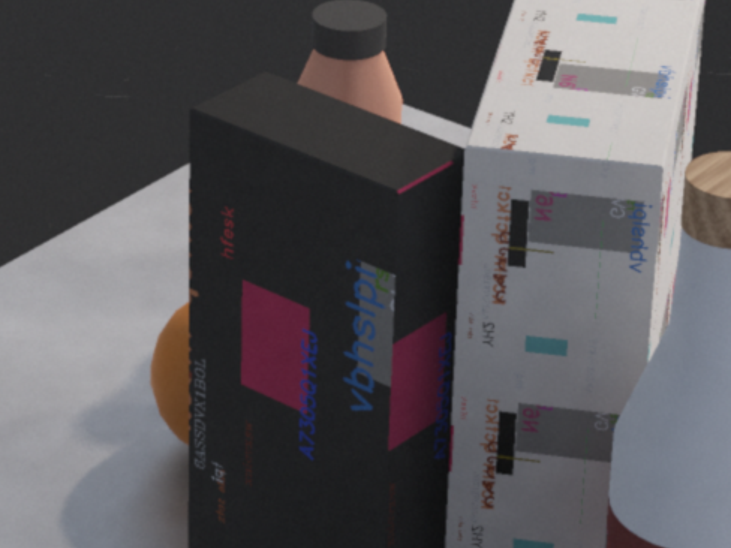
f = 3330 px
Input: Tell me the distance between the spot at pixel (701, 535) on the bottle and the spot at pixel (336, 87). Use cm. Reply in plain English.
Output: 37 cm
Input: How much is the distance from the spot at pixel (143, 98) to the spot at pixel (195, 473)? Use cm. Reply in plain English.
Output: About 180.4 cm.
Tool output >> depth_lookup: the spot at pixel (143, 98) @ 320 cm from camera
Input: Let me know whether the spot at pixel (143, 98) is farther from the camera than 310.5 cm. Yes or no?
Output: yes
